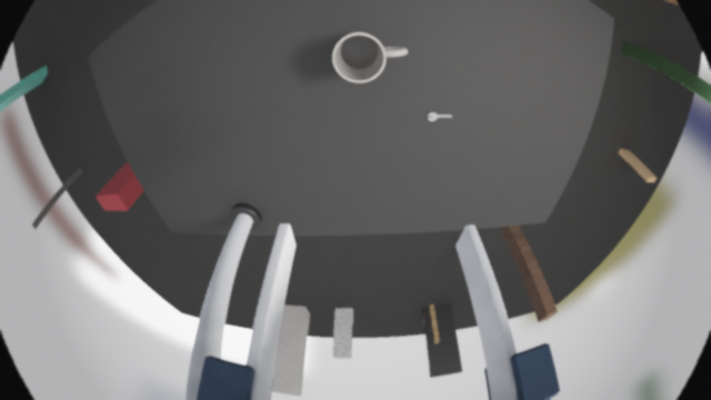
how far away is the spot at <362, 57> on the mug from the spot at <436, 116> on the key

17.7 cm

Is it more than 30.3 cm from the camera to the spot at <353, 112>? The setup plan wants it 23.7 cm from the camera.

Yes

